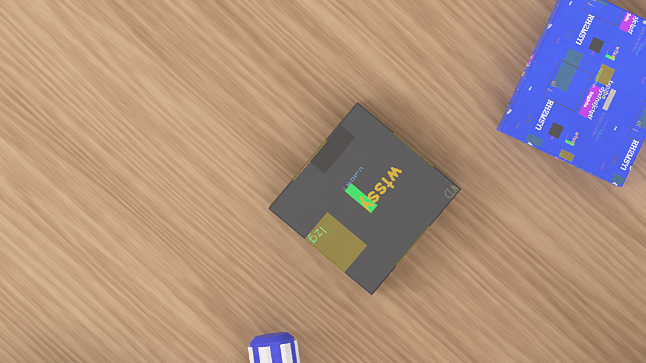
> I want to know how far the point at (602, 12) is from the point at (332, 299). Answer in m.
0.23
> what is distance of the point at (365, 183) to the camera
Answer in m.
1.21
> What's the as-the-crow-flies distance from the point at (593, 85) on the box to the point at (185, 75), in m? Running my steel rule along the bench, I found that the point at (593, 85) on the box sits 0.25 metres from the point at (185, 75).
0.25
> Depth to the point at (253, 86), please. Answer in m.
1.33
